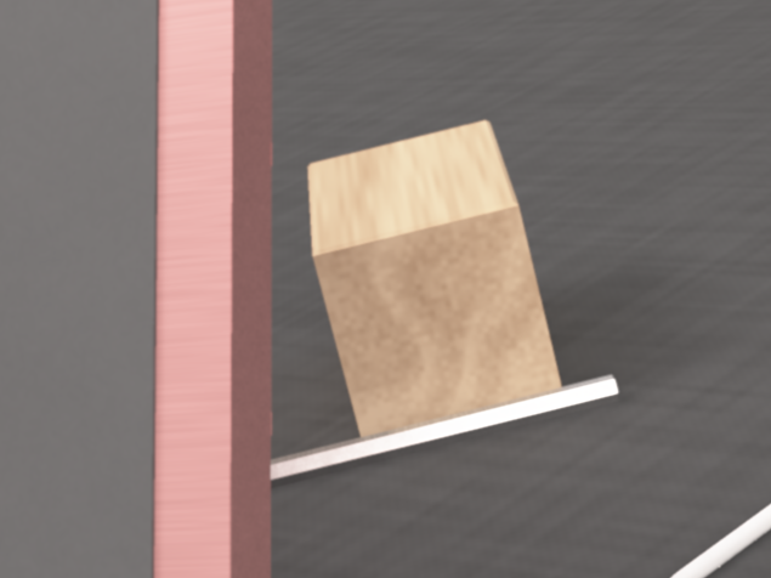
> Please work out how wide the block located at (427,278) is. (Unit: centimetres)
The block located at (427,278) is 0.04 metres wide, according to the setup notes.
4
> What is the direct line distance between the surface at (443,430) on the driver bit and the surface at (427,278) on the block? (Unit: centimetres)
3
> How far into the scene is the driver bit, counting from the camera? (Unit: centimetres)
47.3
